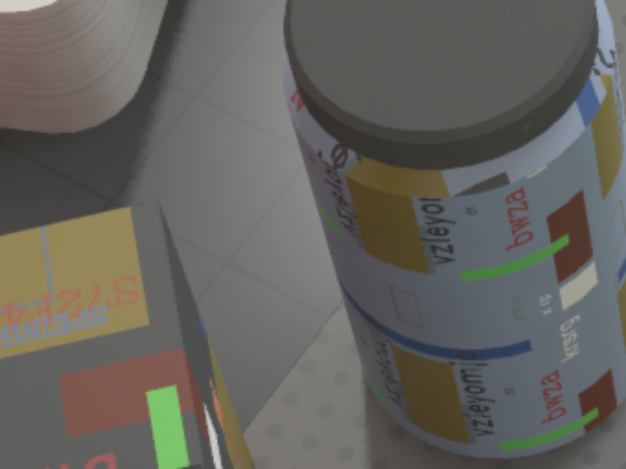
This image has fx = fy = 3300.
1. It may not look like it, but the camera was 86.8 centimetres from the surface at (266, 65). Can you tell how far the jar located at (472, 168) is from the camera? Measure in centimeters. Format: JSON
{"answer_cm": 69}
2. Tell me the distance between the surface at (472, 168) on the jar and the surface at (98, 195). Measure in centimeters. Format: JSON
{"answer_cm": 18.6}
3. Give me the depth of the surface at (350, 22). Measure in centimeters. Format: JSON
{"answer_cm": 69.7}
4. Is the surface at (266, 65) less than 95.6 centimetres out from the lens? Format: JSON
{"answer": true}
